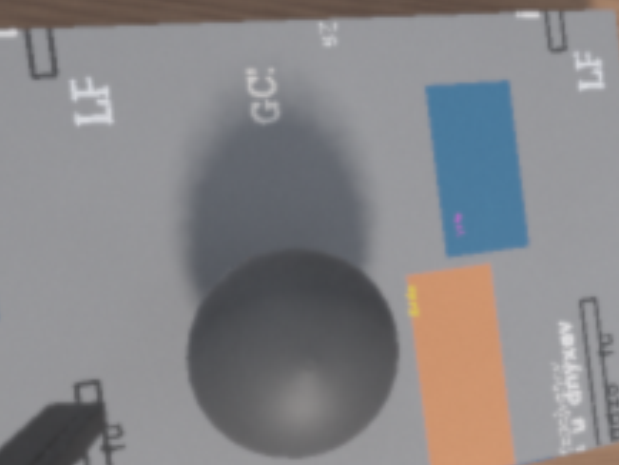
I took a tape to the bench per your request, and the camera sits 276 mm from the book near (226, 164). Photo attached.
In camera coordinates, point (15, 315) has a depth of 265 mm.
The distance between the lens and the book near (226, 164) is 276 mm.
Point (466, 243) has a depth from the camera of 287 mm.
